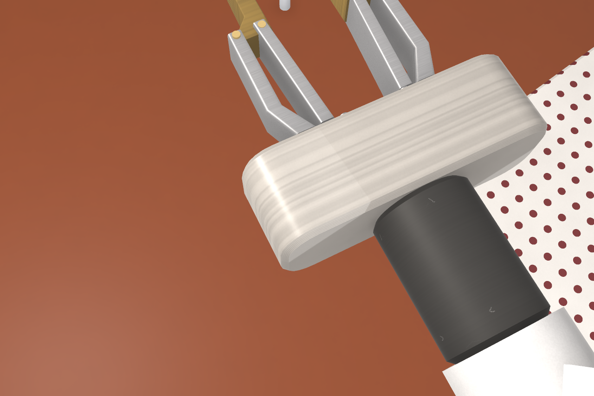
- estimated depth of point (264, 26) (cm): 33.4
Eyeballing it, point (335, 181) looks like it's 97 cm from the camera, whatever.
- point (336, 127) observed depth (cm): 29.7
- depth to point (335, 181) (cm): 28.7
